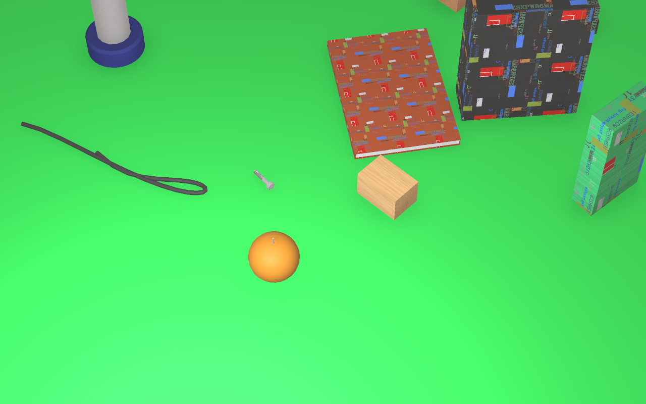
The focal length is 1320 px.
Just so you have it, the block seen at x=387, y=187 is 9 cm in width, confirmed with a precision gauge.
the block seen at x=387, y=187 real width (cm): 9
